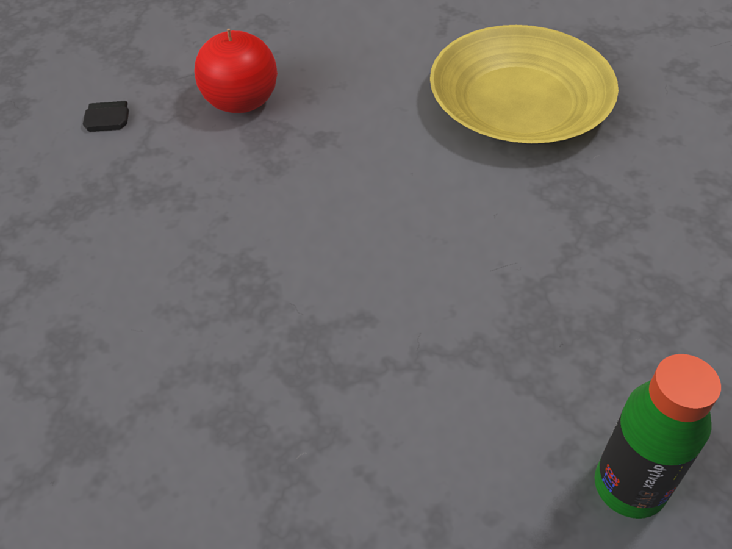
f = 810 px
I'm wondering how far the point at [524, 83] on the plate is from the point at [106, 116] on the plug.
0.356 metres.
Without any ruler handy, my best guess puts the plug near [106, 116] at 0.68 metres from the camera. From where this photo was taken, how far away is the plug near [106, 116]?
0.683 metres.
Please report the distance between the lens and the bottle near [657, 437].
0.4 metres.
